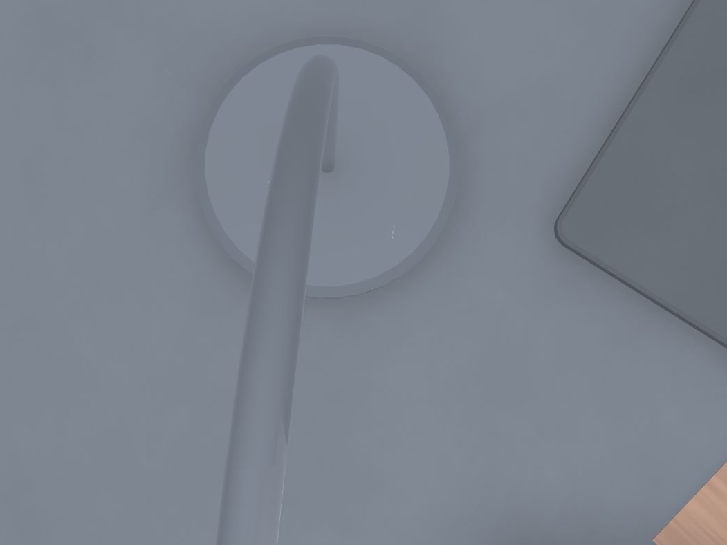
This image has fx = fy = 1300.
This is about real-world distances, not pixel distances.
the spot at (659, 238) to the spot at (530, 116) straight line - 84 mm
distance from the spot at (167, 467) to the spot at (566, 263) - 212 mm
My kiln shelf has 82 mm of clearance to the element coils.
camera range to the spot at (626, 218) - 610 mm
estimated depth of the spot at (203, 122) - 620 mm
